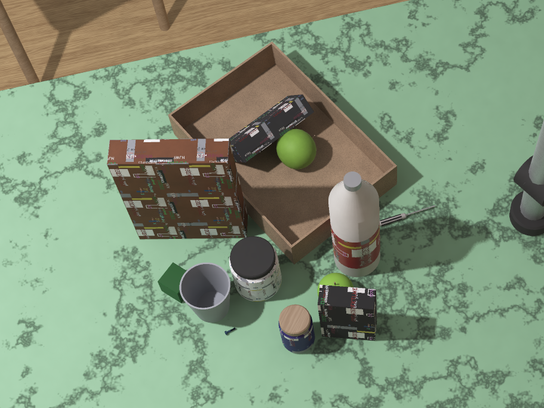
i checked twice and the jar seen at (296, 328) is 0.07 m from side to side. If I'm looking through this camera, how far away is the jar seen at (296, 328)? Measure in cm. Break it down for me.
Real size ≈ 7.0 cm (given)
Opposite edges: (280, 332), (312, 325)
Size in the image = √((312 - 280)² + (332 - 325)²) = 33 px
Focal length ≈ 1200 px
Depth = focal length · real size / size in the image = 1200 · 7.0 / 33 = 254.5 cm
